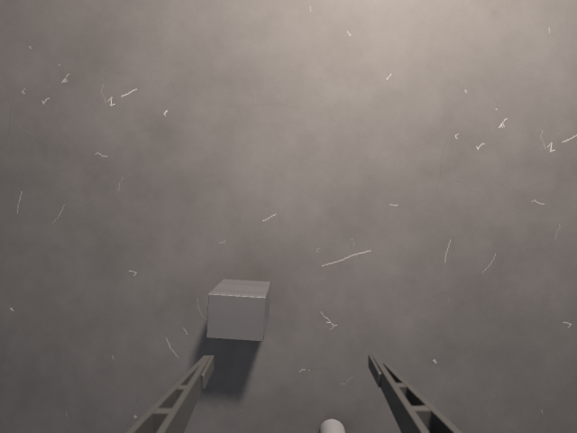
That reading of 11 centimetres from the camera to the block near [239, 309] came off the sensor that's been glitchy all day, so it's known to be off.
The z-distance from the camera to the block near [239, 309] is 21 centimetres.
